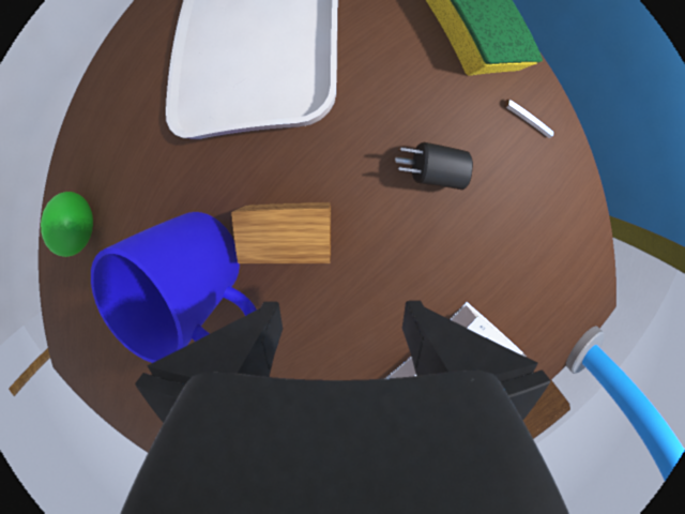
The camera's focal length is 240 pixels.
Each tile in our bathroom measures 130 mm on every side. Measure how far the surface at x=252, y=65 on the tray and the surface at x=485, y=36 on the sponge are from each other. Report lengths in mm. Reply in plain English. As the crow flies, the surface at x=252, y=65 on the tray to the surface at x=485, y=36 on the sponge is 166 mm.
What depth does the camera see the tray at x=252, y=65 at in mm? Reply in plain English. The camera is separated from the tray at x=252, y=65 by 131 mm.
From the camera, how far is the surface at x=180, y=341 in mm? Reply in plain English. Along the camera's viewing axis, the surface at x=180, y=341 is 105 mm out.
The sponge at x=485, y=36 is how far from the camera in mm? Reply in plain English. The distance from the camera to the sponge at x=485, y=36 is 96 mm.
